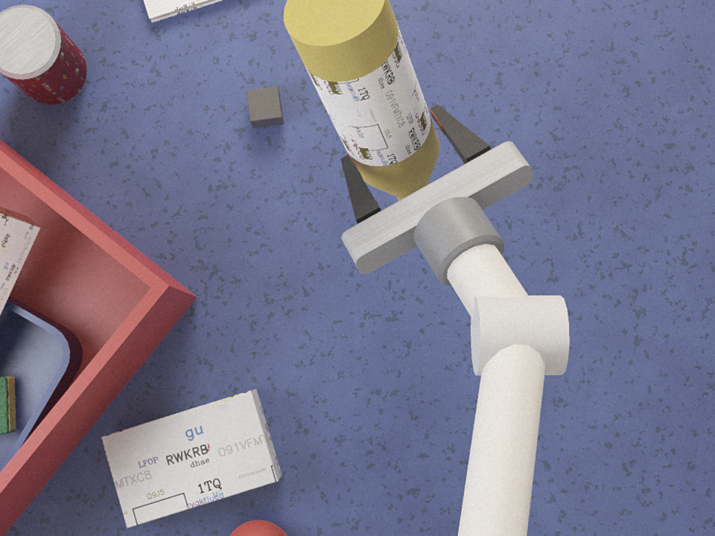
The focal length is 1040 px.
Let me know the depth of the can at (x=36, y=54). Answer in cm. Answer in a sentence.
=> The camera is 100 cm from the can at (x=36, y=54).
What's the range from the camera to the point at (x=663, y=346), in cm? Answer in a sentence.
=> It's 109 cm away.
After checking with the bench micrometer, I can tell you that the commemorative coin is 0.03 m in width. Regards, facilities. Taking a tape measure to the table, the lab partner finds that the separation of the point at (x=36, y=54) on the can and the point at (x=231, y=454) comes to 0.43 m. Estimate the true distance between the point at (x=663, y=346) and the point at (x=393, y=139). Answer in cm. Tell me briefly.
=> Straight line: 43.5 cm.
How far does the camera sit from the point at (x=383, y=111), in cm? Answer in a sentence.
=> It's 78.7 cm away.
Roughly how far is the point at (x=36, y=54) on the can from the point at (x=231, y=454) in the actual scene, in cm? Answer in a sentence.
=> No need to estimate: it's 43 cm.
